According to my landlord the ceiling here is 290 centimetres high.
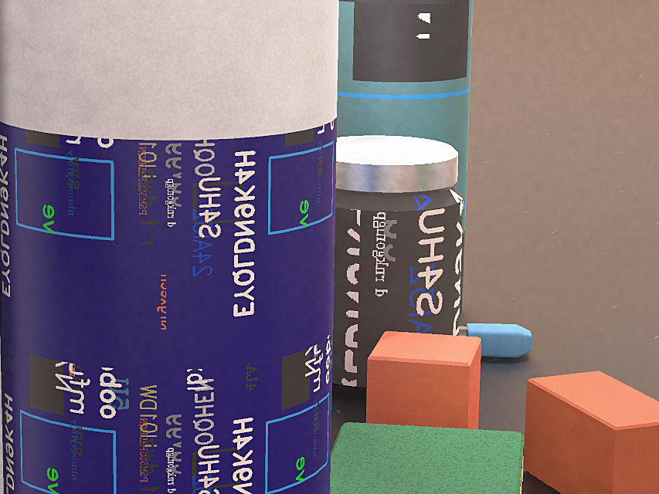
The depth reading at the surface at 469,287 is 94.8 centimetres.
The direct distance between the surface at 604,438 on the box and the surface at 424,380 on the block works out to 8.3 centimetres.
